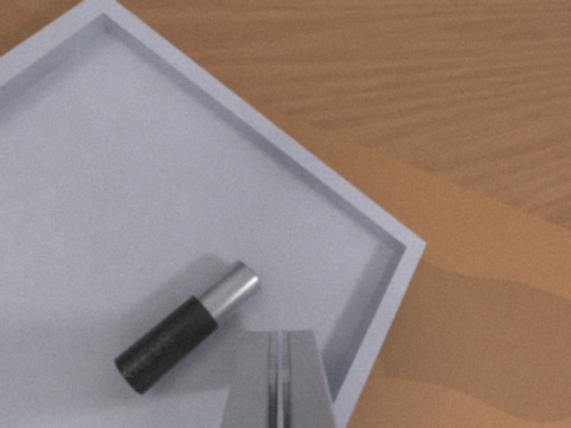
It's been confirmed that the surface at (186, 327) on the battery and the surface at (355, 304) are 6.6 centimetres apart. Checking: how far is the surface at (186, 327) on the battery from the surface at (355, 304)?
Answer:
6.6 centimetres
